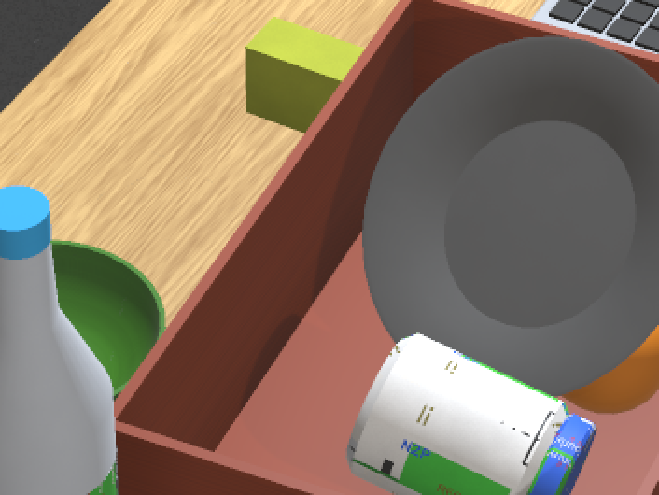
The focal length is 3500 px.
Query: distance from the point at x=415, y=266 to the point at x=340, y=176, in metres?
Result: roughly 0.08 m
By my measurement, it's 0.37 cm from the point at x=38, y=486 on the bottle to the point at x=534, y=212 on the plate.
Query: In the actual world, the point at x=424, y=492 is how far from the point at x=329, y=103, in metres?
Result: roughly 0.24 m
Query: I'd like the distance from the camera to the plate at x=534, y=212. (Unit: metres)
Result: roughly 1.84 m
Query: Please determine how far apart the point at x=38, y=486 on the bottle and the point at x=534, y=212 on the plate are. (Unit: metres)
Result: About 0.37 m, going by the photo. Is 0.37 cm a typo?
